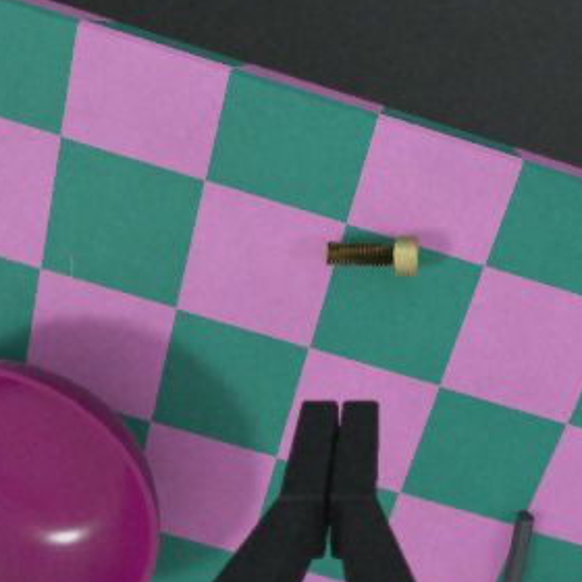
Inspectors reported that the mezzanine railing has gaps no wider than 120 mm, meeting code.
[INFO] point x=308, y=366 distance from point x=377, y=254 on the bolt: 65 mm
